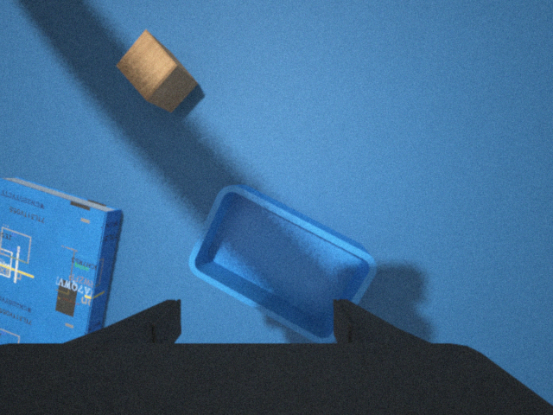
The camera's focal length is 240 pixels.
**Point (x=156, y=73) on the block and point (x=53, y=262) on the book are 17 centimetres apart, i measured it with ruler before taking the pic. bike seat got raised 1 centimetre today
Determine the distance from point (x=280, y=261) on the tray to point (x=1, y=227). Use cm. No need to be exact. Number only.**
23

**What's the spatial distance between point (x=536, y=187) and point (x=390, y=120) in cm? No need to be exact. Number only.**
10

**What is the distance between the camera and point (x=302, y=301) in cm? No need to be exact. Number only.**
18

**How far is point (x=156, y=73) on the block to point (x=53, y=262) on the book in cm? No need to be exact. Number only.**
17

